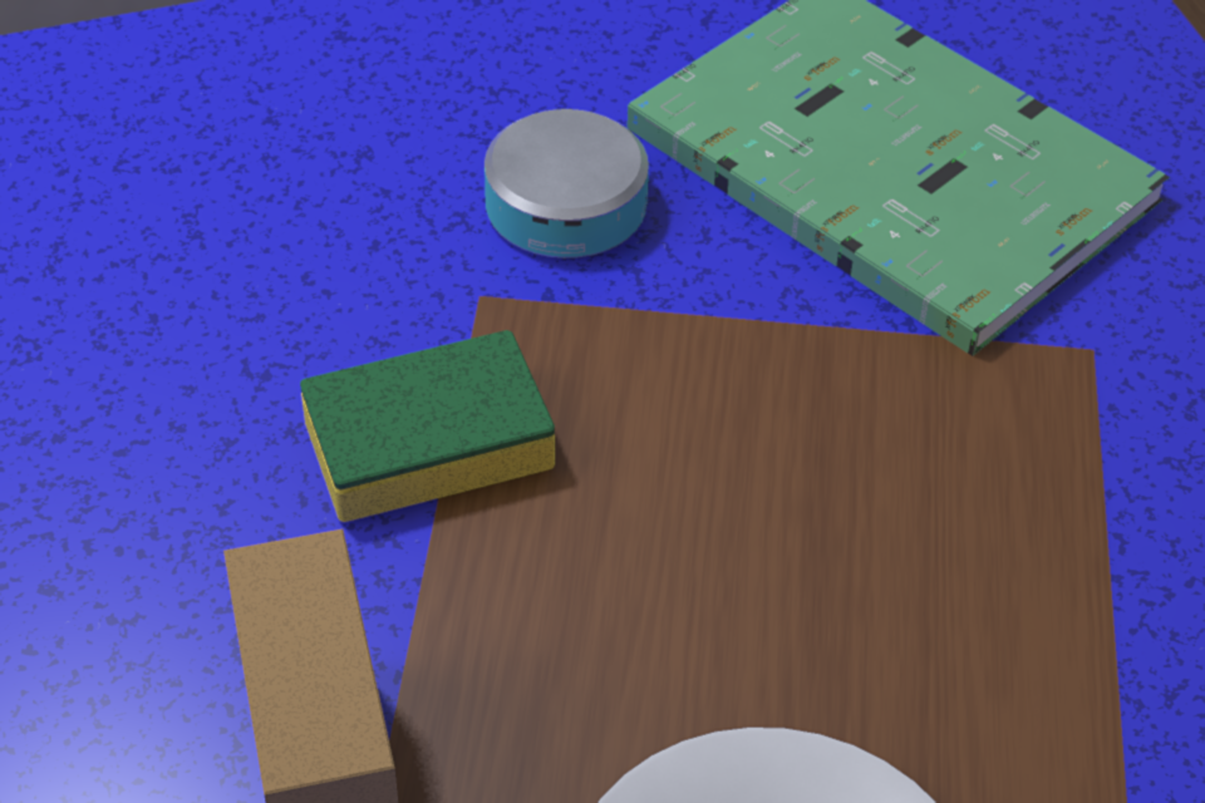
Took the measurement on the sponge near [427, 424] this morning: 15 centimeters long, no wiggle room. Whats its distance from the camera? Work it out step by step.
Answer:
Actual size ≈ 15.0 cm, as given
Endpoints: (315, 452), (540, 394)
Apparent size = √((540 - 315)² + (452 - 394)²) = 232 px
Focal length ≈ 2100 px
Depth = focal length · actual size / apparent size = 2100 · 15.0 / 232 = 135.8 cm
